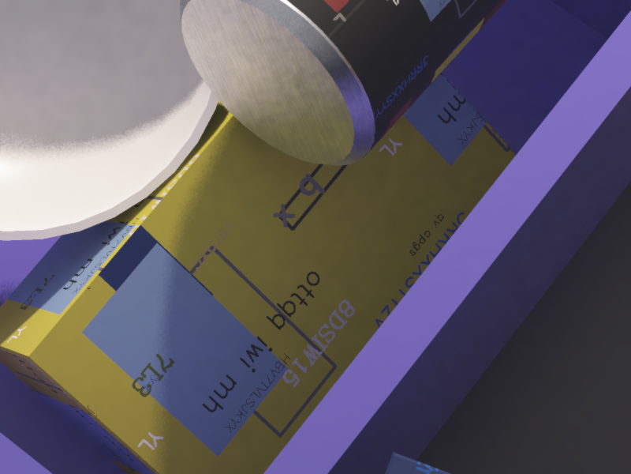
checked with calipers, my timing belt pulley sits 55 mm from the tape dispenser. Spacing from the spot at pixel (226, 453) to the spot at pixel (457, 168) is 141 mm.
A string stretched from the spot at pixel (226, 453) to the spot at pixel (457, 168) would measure 141 mm.
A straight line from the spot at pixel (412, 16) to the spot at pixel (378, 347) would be 113 mm long.
